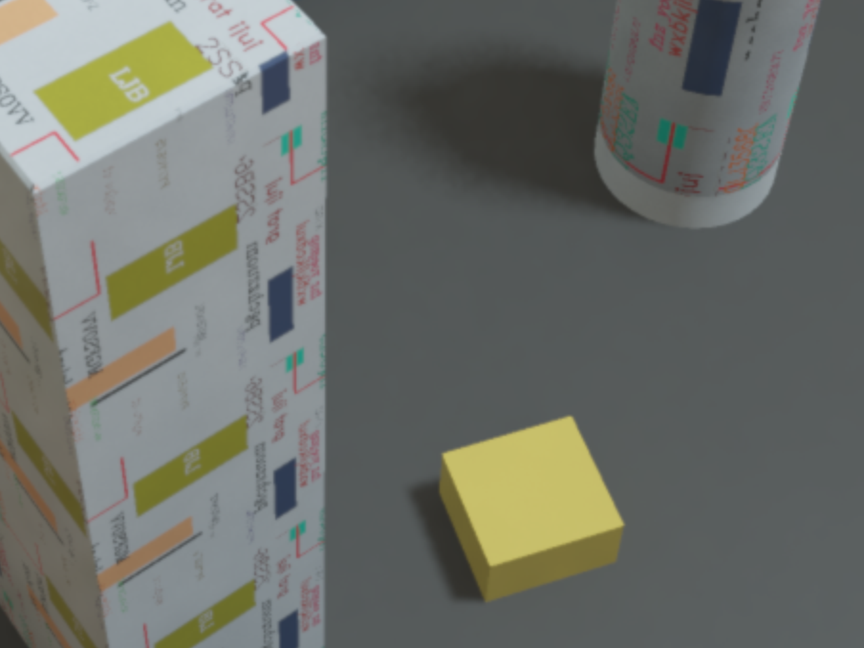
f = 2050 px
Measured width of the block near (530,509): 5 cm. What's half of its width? It works out to 2.5 cm.
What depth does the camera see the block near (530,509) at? The camera is 65.7 cm from the block near (530,509).
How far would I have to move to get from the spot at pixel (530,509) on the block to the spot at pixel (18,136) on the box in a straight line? I get 31.2 cm.
